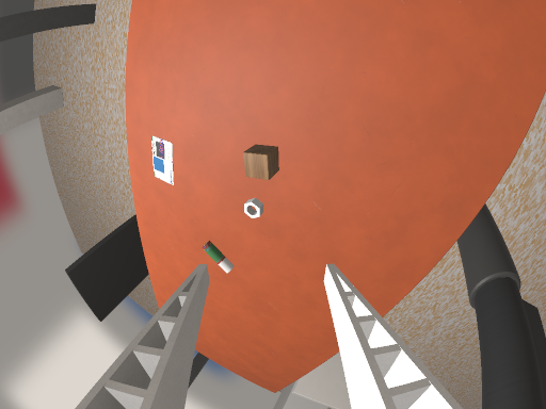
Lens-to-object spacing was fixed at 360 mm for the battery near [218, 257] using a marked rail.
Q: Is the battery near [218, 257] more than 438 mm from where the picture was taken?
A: No
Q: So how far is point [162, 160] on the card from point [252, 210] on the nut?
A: 150 mm
